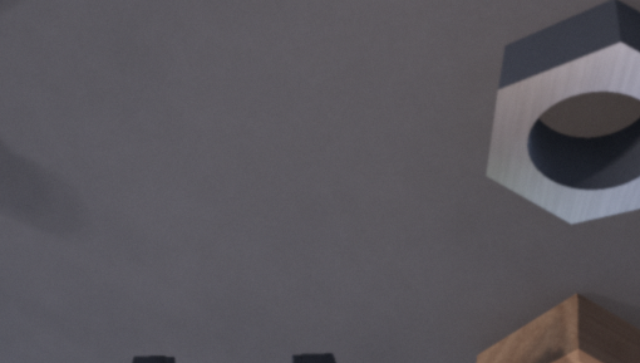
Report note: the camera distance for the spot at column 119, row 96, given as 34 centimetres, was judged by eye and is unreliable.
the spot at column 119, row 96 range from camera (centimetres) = 12.4
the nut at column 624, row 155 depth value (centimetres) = 9.5
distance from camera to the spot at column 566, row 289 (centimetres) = 12.3
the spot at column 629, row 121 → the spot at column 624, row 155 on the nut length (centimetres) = 0.7
